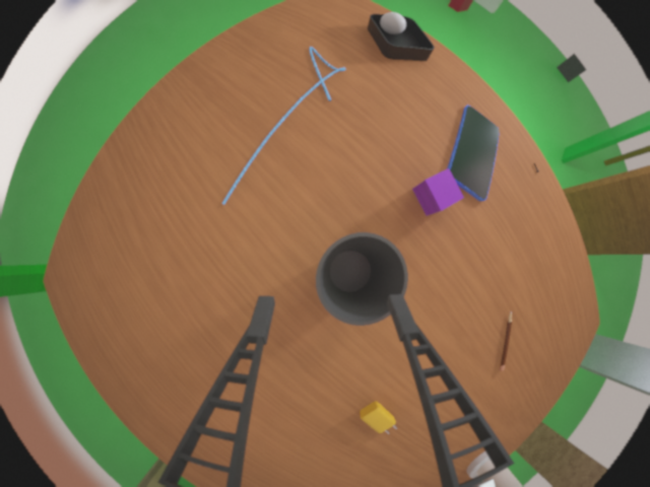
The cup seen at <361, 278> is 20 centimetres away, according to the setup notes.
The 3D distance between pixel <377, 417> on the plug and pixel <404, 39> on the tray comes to 48 centimetres.
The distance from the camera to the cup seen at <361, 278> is 20 centimetres.
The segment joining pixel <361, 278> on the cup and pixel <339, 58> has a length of 26.1 centimetres.
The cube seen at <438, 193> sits 17.7 centimetres from the camera.
